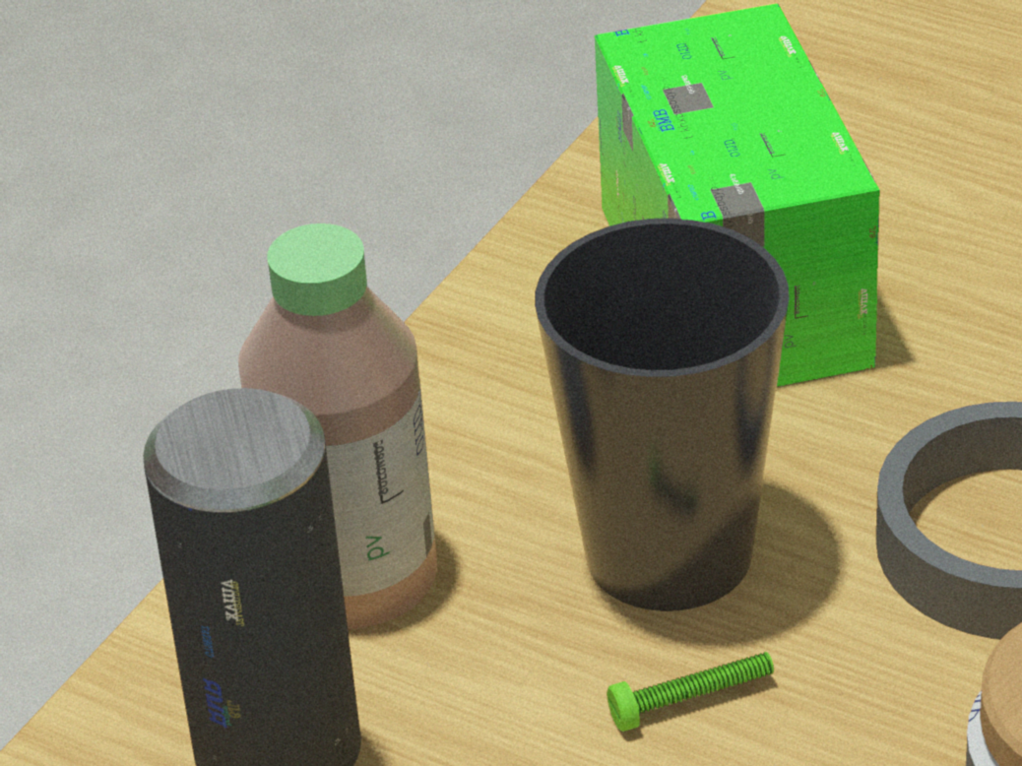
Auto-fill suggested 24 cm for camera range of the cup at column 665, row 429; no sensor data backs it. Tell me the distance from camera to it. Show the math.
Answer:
Real size ≈ 12.9 cm
Edge pixels: (645, 218), (722, 597)
Size in the image = √((722 − 645)² + (597 − 218)²) = 387 px
Focal length ≈ 3210 px
Depth = focal length × real size ÷ size in the image = 3210 × 12.9 ÷ 387 = 107.0 cm
